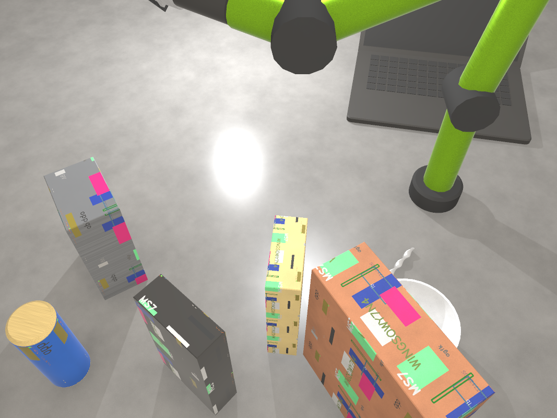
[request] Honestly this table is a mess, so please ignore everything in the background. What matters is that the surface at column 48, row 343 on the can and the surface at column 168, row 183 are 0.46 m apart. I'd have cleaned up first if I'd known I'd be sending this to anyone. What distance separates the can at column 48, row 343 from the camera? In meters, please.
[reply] 0.679 m
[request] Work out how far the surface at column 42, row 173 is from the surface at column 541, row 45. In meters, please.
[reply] 1.314 m
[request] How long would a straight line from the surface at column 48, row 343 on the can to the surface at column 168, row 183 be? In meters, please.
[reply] 0.46 m
